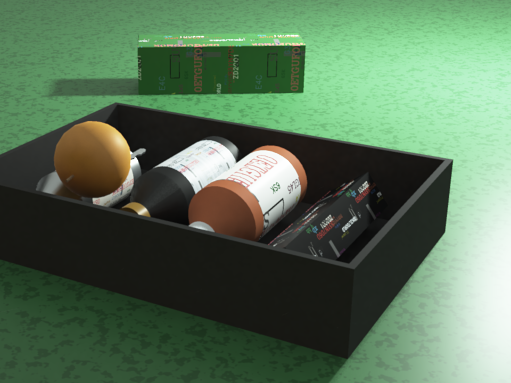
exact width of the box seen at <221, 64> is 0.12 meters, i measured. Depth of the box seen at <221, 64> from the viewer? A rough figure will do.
1.77 meters.

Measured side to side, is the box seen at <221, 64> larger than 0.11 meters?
Yes.

